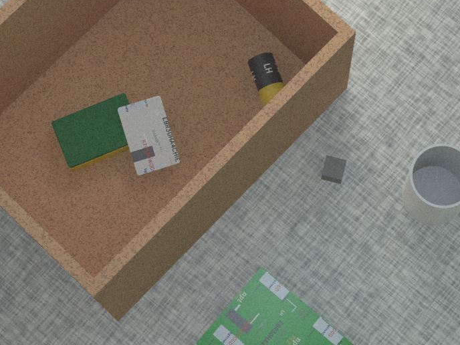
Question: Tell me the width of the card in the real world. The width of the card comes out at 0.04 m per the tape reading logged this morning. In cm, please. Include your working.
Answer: Physical span = 4.0 cm (given)
Answer: 4.0 cm
